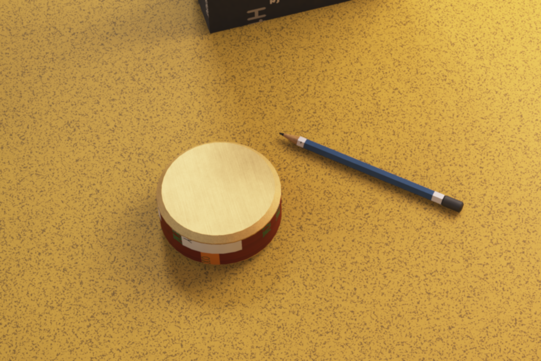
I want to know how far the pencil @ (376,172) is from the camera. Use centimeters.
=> 89.6
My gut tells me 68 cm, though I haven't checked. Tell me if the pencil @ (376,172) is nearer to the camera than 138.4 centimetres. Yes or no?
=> yes
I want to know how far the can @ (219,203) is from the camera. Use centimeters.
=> 85
